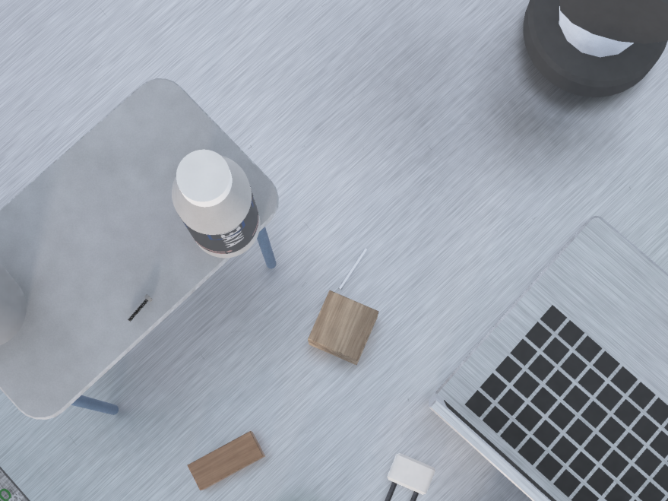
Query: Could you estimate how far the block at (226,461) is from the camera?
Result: Around 928 mm
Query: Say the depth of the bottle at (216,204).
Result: Around 657 mm
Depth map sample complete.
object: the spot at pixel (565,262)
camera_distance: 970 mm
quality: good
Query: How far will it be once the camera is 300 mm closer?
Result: 670 mm
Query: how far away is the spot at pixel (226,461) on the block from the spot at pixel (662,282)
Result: Around 388 mm
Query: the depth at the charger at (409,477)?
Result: Around 935 mm
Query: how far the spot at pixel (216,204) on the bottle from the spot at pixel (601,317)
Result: Around 427 mm
